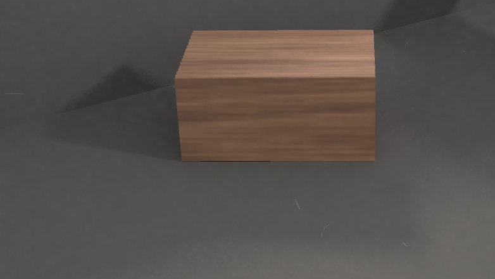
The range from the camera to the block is 0.305 metres.
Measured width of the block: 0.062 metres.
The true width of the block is 0.062 metres.
